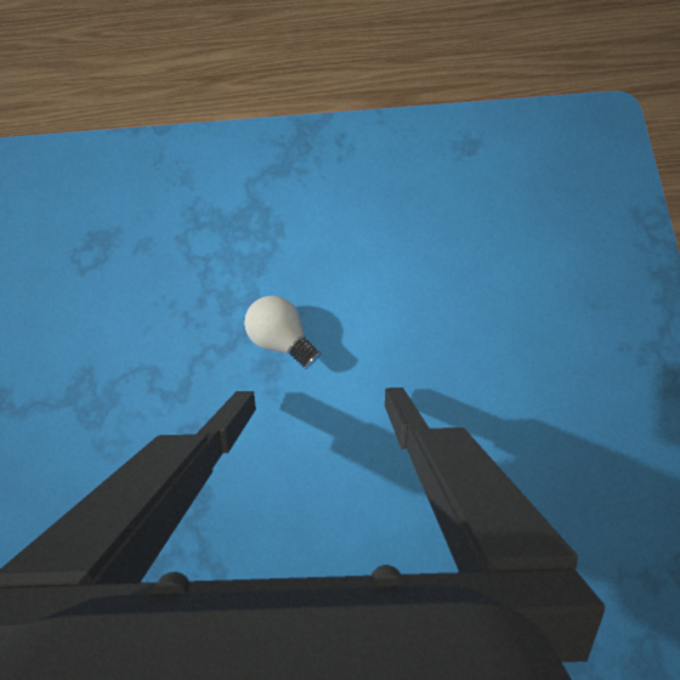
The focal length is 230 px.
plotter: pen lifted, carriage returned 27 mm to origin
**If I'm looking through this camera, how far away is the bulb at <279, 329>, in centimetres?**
12.1

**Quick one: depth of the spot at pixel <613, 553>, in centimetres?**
12.7

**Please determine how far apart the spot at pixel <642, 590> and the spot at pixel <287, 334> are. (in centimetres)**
23.2

